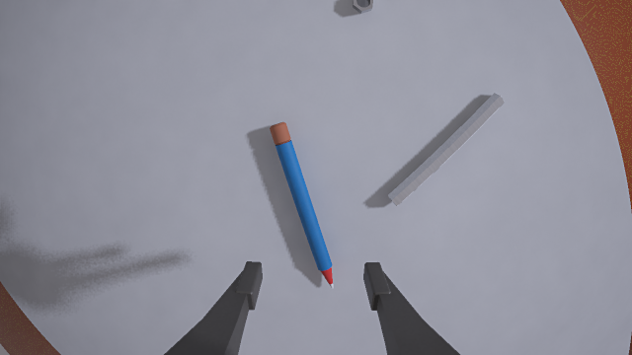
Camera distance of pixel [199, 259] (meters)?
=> around 0.173m
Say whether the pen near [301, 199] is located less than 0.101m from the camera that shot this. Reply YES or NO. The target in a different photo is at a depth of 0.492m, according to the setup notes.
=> NO
